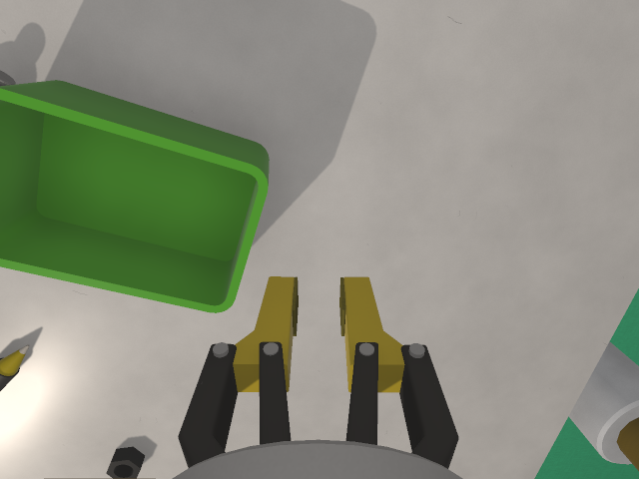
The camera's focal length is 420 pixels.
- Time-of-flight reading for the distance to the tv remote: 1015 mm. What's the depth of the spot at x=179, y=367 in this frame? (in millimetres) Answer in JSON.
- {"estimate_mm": 340}
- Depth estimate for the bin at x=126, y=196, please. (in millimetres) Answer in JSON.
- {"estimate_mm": 276}
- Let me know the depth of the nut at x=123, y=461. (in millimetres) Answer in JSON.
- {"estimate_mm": 357}
